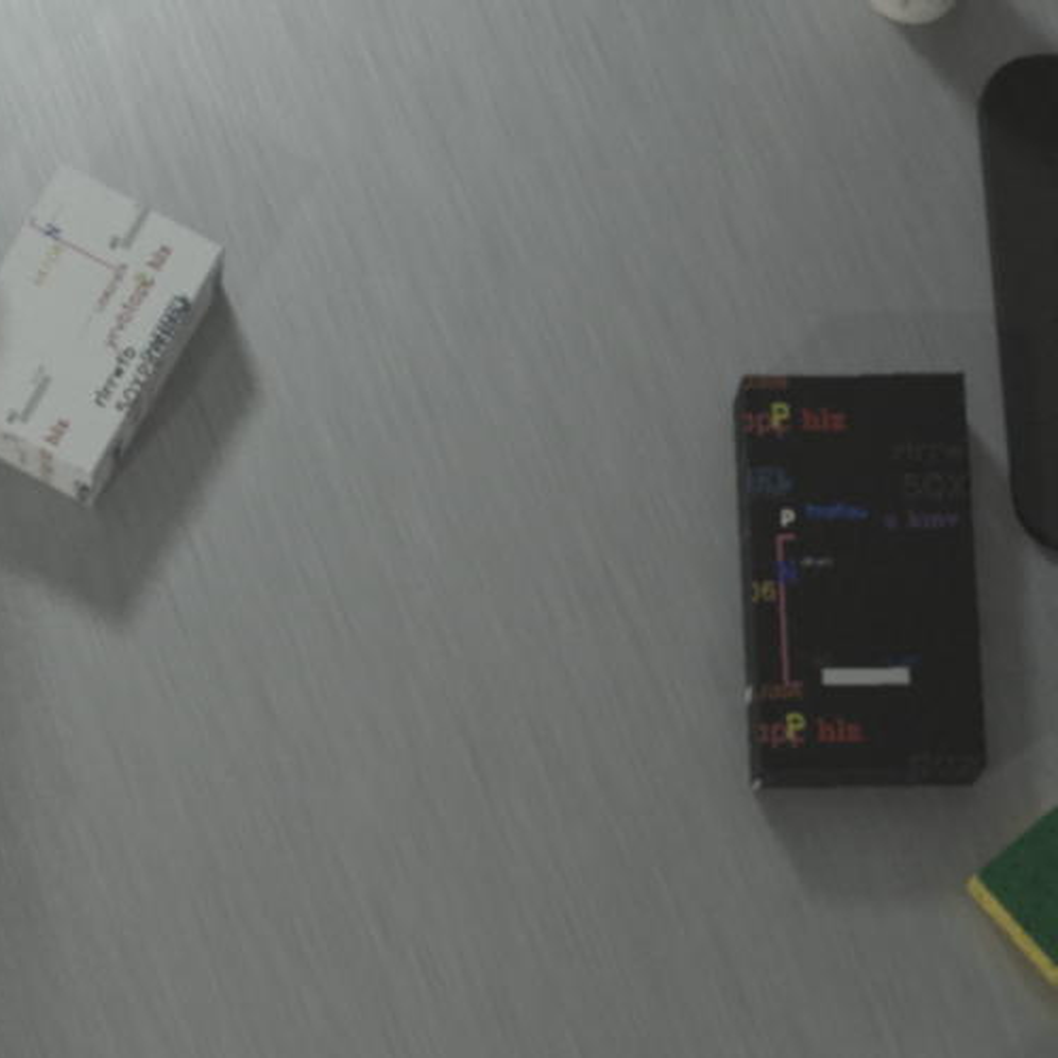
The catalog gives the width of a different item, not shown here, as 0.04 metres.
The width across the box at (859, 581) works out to 0.09 metres.
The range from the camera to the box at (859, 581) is 2.05 metres.
